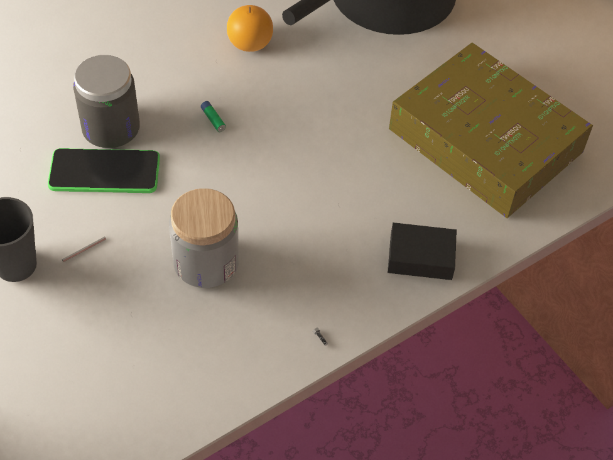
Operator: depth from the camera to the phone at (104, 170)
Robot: The phone at (104, 170) sits about 1.47 metres away.
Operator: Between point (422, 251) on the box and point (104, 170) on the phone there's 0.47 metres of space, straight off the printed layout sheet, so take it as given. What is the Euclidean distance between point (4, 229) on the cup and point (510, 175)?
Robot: It comes to 0.7 metres.
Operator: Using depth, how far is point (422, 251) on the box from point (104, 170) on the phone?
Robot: It comes to 0.47 metres.
